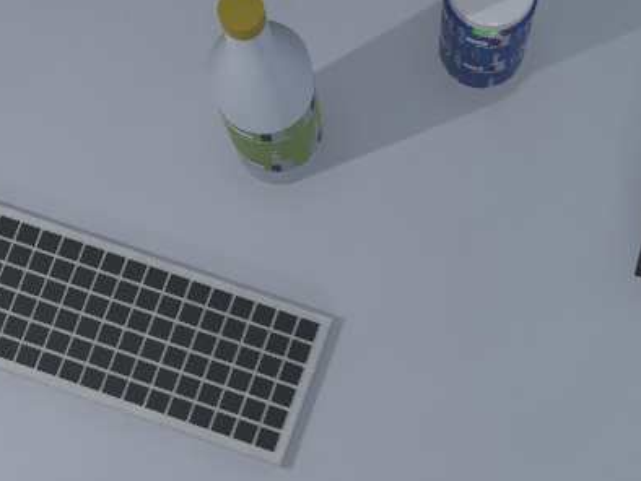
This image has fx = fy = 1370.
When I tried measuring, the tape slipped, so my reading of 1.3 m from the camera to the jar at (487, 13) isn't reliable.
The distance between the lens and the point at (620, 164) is 1.161 m.
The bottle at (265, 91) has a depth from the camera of 0.97 m.
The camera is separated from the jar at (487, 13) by 1.041 m.
